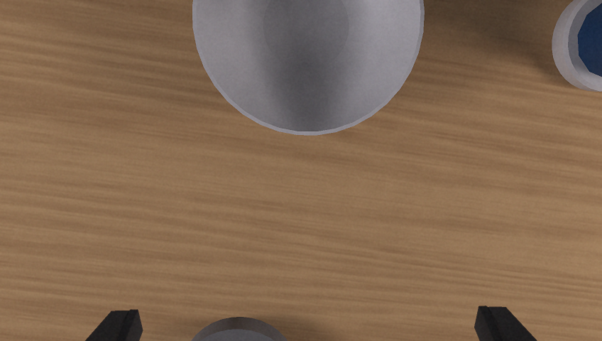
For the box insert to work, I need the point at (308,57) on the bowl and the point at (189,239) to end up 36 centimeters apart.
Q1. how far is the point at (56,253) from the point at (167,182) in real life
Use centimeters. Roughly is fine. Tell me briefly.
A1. Around 12 centimeters.

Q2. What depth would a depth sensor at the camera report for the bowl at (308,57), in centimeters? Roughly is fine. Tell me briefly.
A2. 43 centimeters.

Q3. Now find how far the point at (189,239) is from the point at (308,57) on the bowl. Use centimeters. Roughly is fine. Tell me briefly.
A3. About 20 centimeters.

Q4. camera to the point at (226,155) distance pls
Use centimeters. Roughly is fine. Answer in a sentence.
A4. The depth is 45 centimeters.

